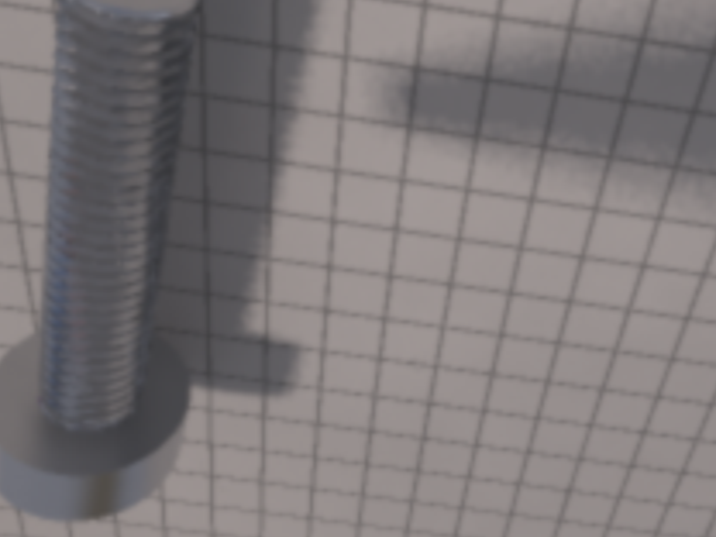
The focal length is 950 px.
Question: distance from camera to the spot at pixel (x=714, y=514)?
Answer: about 0.188 meters

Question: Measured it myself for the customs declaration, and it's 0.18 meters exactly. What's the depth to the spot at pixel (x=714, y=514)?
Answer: 0.18 meters

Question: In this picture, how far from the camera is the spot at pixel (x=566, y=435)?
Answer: about 0.171 meters

